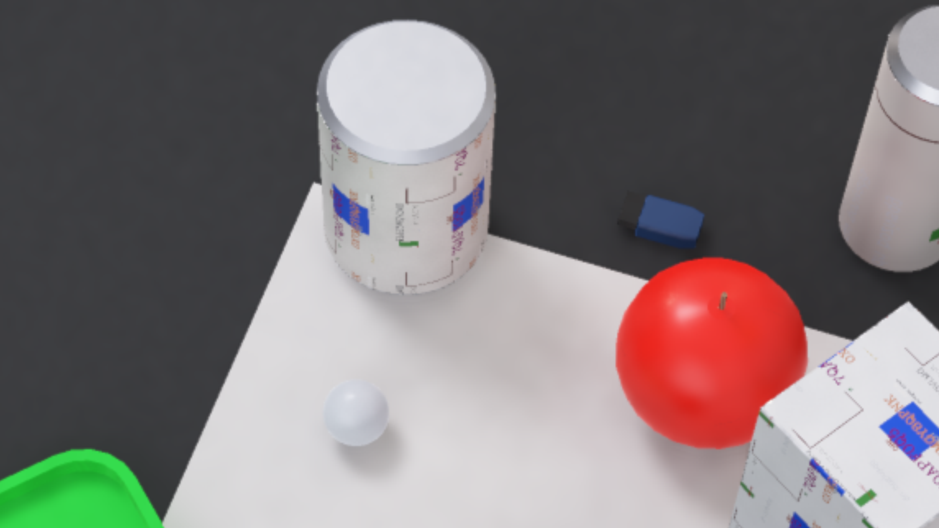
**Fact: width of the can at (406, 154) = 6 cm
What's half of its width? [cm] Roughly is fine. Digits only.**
3

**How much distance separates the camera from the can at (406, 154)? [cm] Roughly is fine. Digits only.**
83

